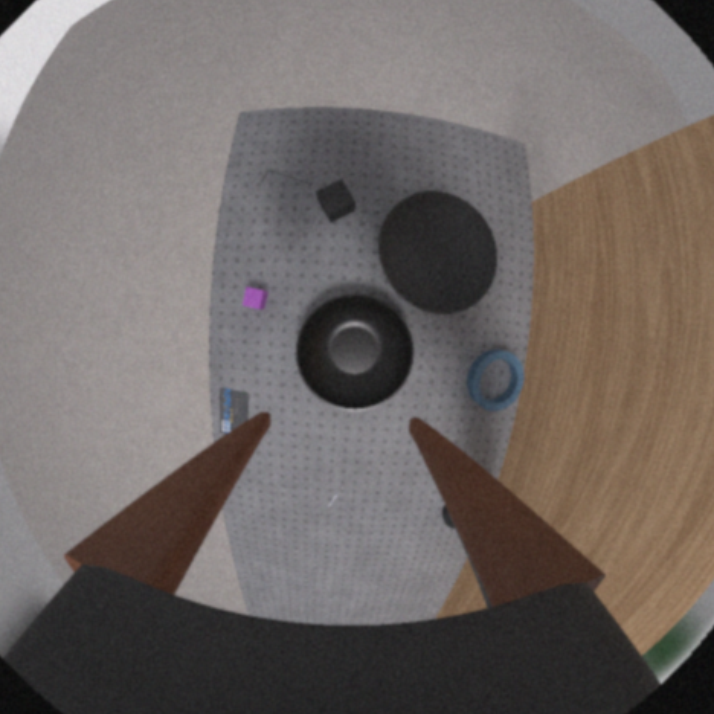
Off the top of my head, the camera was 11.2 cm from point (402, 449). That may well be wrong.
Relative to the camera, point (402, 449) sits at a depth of 47.7 cm.
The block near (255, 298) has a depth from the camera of 39.7 cm.
